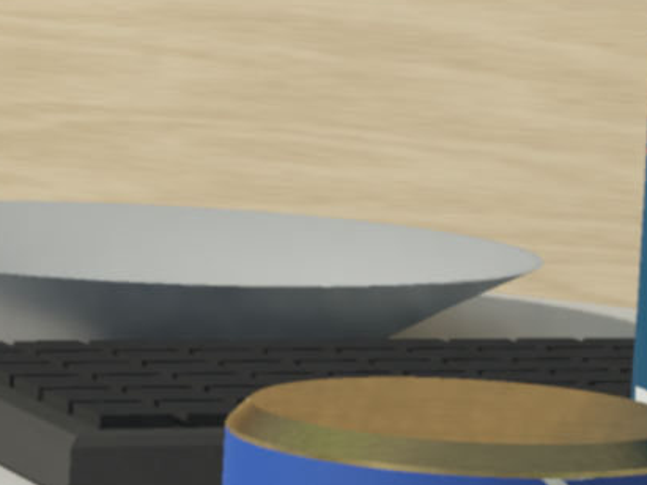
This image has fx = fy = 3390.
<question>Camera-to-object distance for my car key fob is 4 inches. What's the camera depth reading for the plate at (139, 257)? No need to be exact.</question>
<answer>42 inches.</answer>
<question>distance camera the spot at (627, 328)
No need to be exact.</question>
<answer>Maybe 41 inches.</answer>
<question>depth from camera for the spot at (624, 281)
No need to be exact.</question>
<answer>Somewhere near 52 inches.</answer>
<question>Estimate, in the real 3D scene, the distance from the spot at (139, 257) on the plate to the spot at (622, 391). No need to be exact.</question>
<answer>I'd say 13 inches.</answer>
